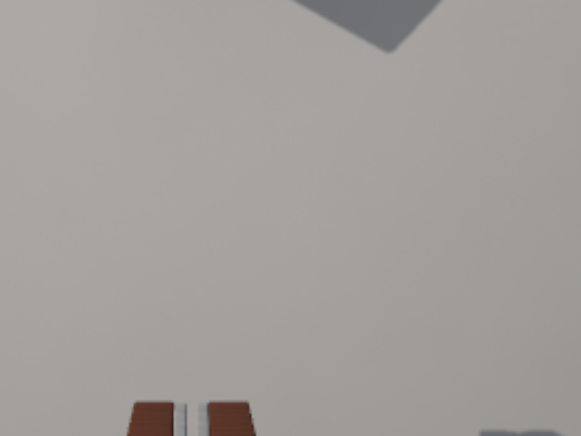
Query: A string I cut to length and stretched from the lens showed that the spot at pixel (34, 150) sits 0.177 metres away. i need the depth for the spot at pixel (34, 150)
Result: 0.177 metres
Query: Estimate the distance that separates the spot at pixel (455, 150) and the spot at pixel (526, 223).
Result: 0.035 metres
